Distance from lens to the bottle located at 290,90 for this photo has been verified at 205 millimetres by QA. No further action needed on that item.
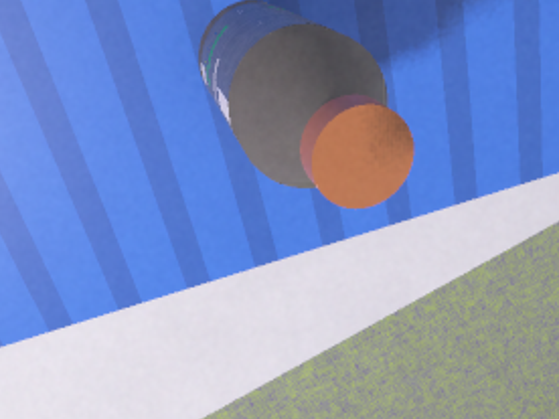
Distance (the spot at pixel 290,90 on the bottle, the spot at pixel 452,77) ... 195 millimetres
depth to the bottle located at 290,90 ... 205 millimetres
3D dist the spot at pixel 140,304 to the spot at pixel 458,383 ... 1065 millimetres
